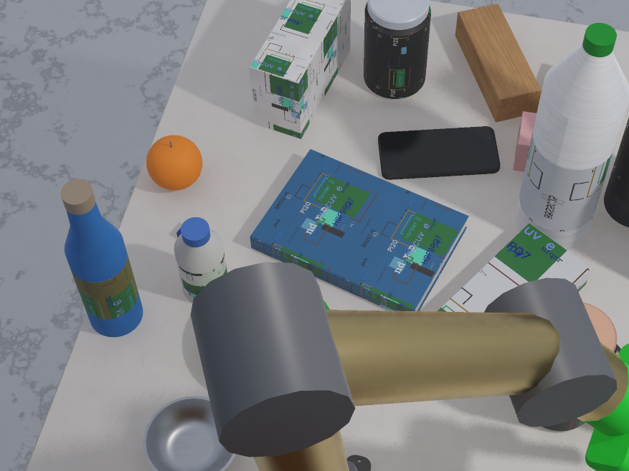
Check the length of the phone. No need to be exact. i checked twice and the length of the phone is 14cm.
14cm.
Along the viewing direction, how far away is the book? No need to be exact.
132cm from the camera.
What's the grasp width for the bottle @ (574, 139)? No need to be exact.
8cm wide.
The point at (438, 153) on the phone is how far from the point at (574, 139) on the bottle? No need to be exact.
I get 26cm.
